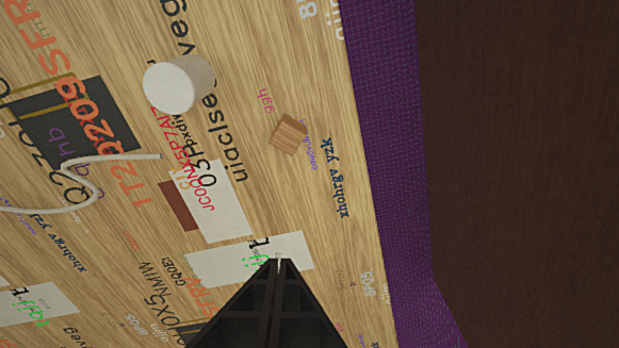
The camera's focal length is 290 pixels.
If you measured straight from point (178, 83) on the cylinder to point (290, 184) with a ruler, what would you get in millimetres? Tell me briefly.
Around 171 millimetres.

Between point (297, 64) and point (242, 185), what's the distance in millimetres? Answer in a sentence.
It's about 157 millimetres.

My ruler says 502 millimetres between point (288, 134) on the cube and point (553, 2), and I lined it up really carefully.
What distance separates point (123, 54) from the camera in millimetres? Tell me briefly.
Depth: 284 millimetres.

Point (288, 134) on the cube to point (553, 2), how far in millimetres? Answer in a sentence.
The answer is 502 millimetres.

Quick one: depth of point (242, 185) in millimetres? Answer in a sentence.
That's 357 millimetres.

